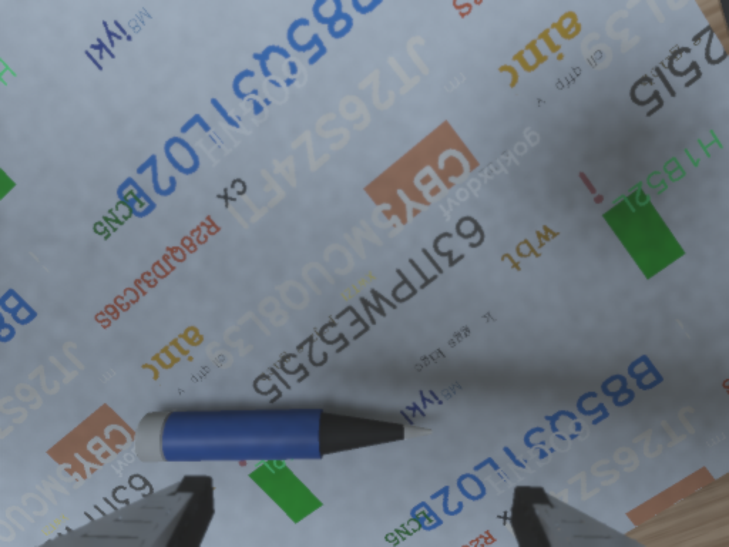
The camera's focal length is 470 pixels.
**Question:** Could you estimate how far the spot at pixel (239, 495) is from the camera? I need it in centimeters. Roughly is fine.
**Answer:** 18

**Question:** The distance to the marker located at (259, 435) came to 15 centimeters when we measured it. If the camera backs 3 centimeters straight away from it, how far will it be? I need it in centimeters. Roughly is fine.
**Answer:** 18

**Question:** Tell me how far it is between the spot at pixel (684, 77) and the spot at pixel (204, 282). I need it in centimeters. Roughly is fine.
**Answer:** 16

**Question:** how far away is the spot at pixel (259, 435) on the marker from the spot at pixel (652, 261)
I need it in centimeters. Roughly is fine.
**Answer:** 14

